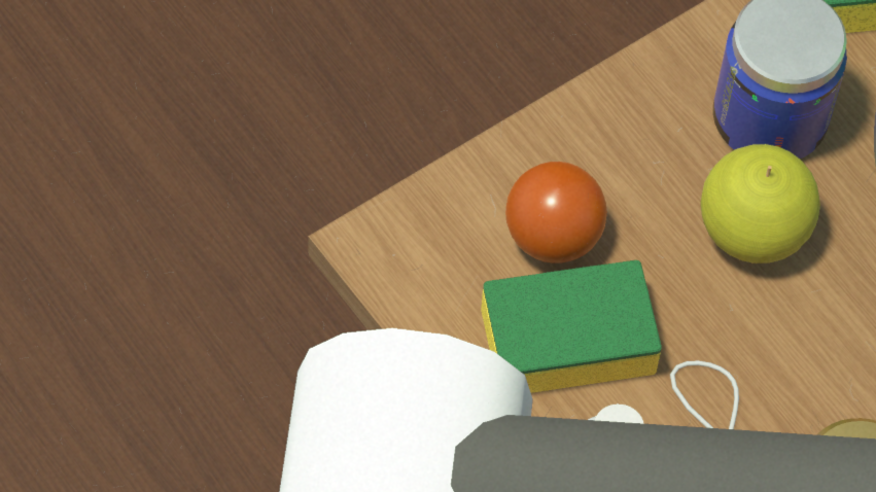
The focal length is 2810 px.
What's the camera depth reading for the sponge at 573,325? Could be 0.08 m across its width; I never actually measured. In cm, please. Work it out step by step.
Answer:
True size ≈ 7.6 cm
Opposite edges: (562, 270), (579, 385)
Apparent size = √((579 − 562)² + (385 − 270)²) = 116 px
Distance from the camera = focal length × true size / apparent size = 2810 × 7.6 / 116 = 184.1 cm
